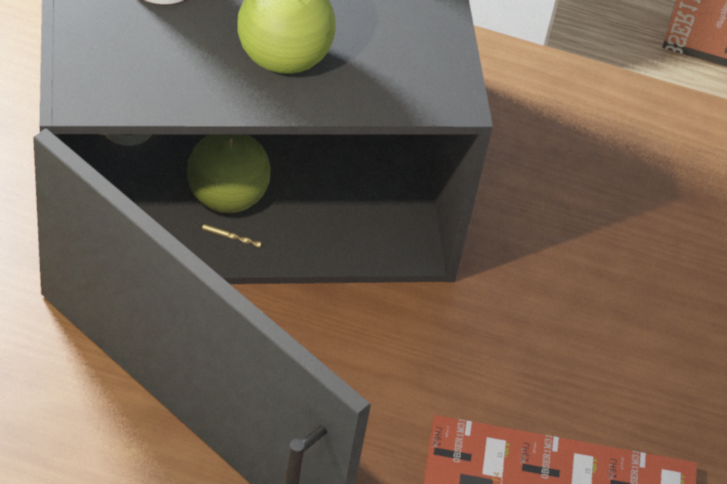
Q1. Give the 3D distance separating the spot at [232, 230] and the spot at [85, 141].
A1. approx. 0.18 metres

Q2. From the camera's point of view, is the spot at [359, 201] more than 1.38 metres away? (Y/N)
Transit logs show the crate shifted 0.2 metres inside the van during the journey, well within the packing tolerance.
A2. Y

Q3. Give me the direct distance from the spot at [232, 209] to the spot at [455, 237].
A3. approx. 0.21 metres

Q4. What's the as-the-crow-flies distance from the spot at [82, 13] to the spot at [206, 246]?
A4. approx. 0.25 metres

